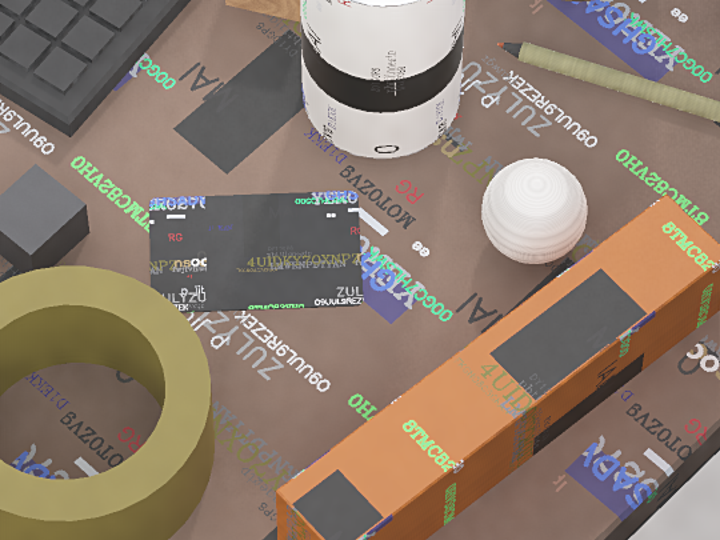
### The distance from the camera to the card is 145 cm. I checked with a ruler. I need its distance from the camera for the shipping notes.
145 cm

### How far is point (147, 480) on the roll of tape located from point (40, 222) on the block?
14 cm

